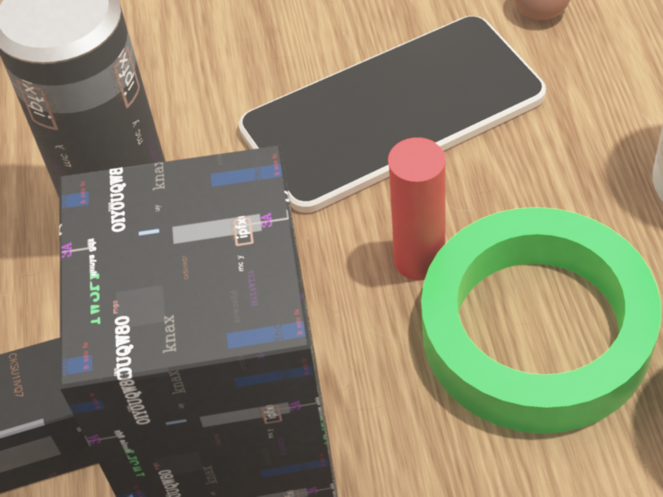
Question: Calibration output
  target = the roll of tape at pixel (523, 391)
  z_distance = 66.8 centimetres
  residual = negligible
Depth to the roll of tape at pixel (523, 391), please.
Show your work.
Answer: Depth ~ 66.8 cm (from the question)
Answer: 66.8 cm
